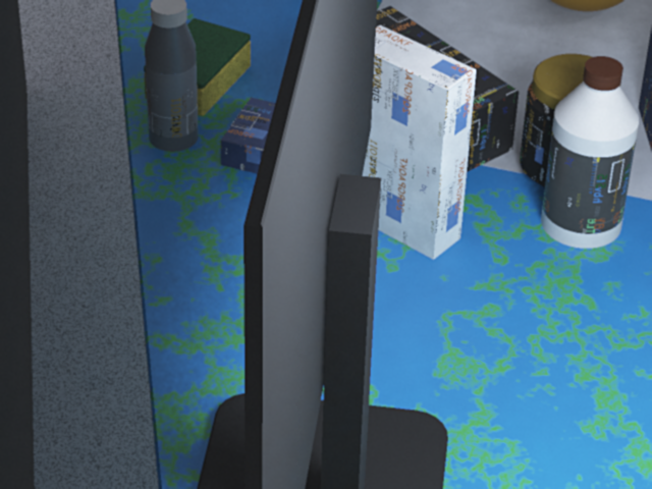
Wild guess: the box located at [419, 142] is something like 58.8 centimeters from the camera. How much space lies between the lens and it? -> around 139.3 centimeters
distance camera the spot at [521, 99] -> around 163 centimeters
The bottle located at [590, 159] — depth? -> around 141 centimeters
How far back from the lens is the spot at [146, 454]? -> around 213.2 centimeters
